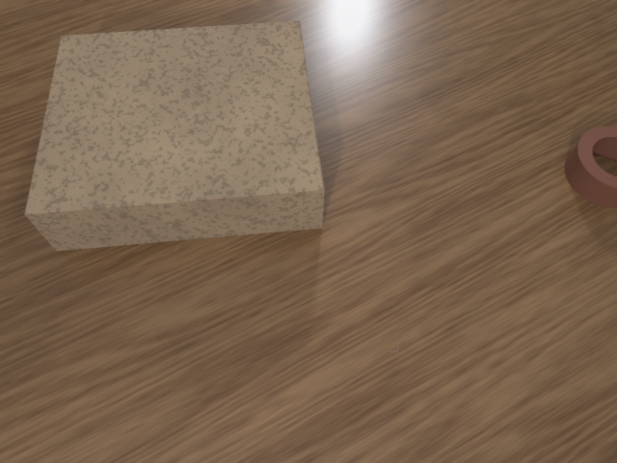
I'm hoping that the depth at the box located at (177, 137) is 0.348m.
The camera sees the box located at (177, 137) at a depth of 0.291m.
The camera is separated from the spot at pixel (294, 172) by 0.28m.
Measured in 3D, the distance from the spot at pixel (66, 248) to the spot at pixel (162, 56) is 0.131m.
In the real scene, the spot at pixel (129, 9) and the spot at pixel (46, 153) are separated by 0.183m, point to point.
